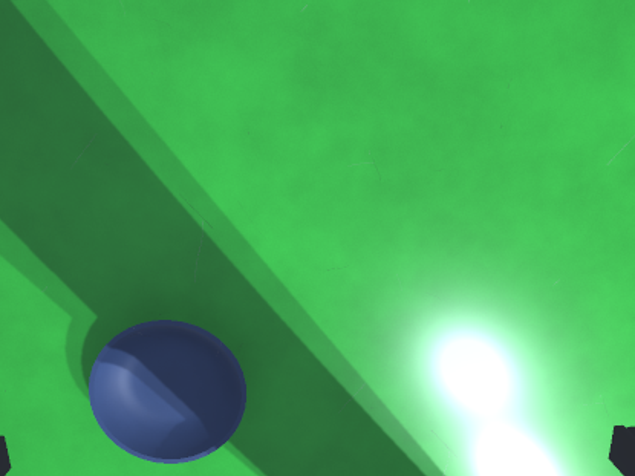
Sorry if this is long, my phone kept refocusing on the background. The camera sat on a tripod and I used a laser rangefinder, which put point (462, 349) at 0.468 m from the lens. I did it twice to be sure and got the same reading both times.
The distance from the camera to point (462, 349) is 0.468 m.
